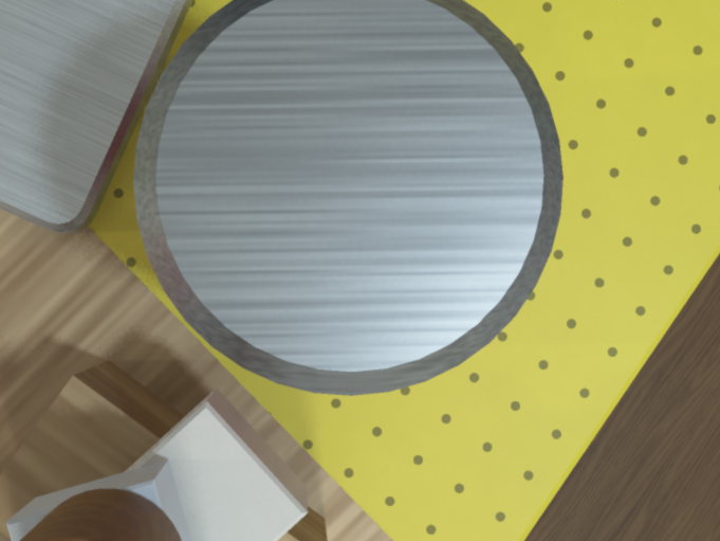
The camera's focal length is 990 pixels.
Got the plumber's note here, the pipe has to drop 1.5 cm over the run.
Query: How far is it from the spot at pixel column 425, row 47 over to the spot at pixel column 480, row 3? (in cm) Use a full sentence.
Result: Measured in 3D, the distance from the spot at pixel column 425, row 47 to the spot at pixel column 480, row 3 is 13.3 cm.
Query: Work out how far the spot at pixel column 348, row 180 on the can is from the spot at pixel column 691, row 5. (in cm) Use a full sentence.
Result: Going straight from the spot at pixel column 348, row 180 on the can to the spot at pixel column 691, row 5 covers 16.9 cm.
